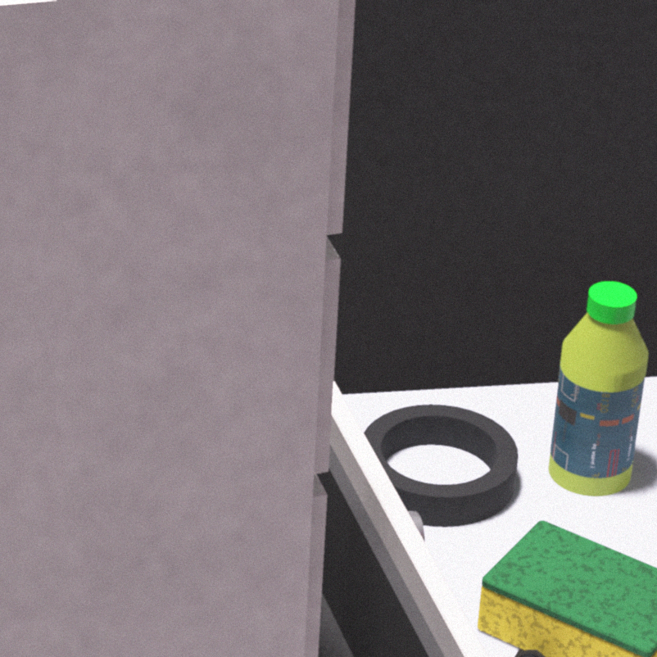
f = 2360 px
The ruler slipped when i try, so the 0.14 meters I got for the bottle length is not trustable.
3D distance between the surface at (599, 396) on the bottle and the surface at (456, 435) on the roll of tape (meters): 0.12
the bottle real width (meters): 0.05
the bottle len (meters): 0.15
